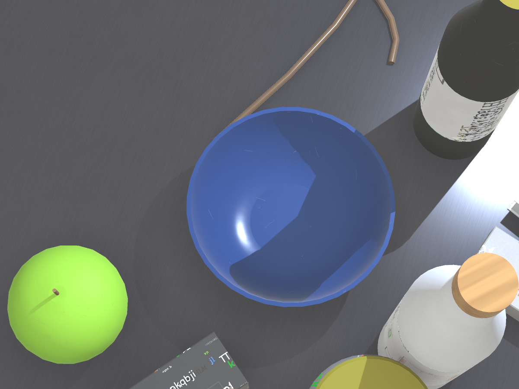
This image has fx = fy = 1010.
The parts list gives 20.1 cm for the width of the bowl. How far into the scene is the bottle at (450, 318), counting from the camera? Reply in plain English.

The bottle at (450, 318) sits 75.3 cm from the camera.

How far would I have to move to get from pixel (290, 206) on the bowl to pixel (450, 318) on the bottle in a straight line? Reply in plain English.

The 3D distance between pixel (290, 206) on the bowl and pixel (450, 318) on the bottle comes to 32.2 cm.

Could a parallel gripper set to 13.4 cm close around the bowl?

no

